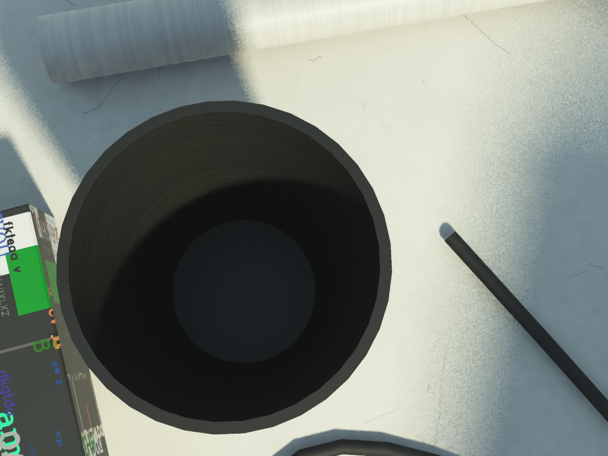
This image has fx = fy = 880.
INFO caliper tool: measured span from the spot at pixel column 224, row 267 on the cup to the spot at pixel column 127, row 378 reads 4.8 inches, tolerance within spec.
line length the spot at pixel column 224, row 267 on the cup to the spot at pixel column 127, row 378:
4.8 inches
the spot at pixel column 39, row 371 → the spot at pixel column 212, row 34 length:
6 inches
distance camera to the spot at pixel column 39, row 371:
13.1 inches
